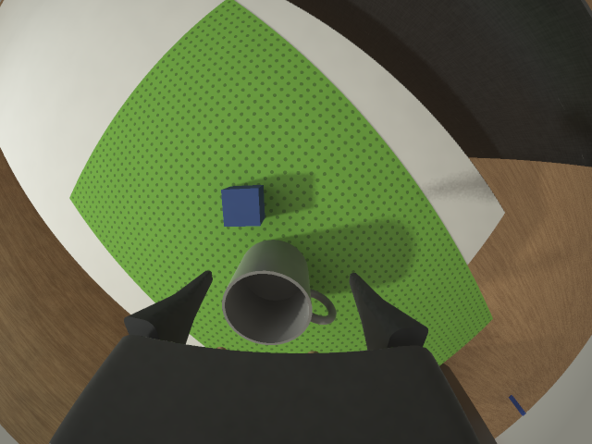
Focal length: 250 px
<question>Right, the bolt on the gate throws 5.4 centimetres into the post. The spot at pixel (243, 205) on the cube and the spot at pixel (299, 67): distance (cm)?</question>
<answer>17.8</answer>
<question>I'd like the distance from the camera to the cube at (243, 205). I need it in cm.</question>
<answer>25.5</answer>
